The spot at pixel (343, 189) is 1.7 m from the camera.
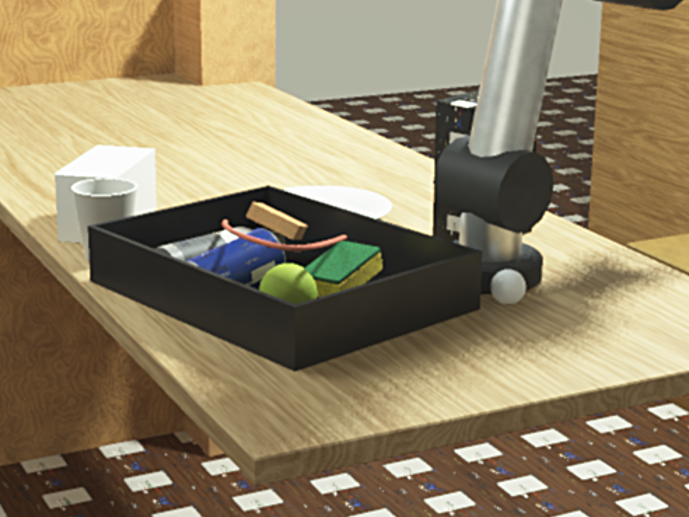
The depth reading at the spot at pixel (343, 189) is 1.7 m.
